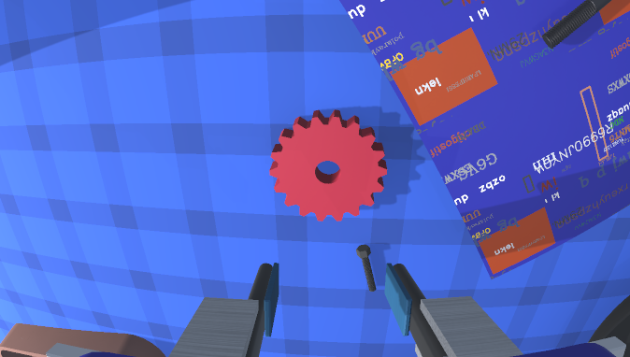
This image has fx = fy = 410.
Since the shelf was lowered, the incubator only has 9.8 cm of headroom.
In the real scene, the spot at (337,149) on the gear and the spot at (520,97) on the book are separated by 7.7 cm, point to point.
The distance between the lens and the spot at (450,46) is 12.6 cm.
